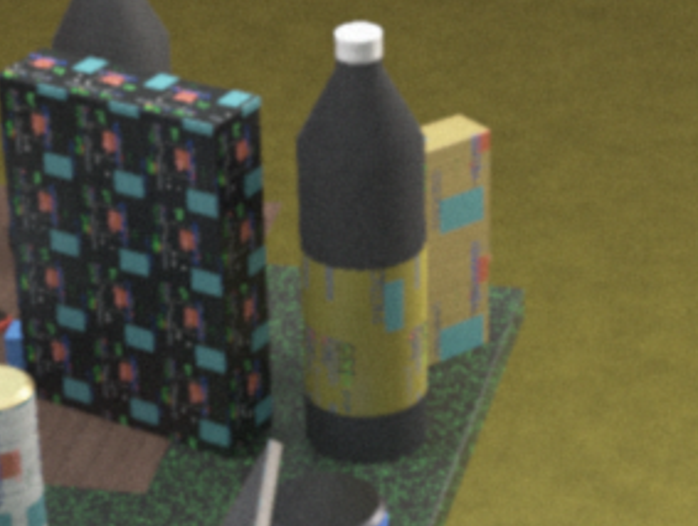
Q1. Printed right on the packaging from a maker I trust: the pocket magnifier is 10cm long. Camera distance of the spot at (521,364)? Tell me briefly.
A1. Estimated at 318cm.

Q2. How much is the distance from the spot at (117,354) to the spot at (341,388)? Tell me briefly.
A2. Around 17cm, point to point.

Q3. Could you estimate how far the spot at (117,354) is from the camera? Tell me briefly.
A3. It's roughly 182cm from the lens.

